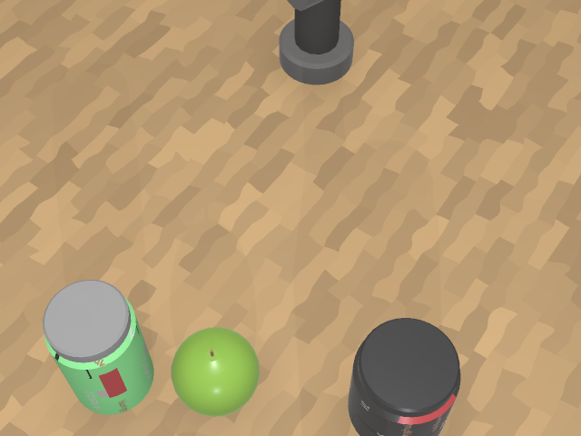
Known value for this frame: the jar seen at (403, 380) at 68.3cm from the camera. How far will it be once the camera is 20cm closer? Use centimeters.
48.3cm.
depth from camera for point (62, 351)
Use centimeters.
Approx. 67cm.
